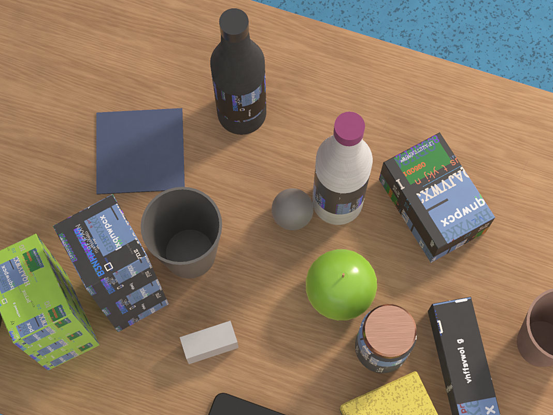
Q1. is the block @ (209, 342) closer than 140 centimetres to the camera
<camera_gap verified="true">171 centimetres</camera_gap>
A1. no

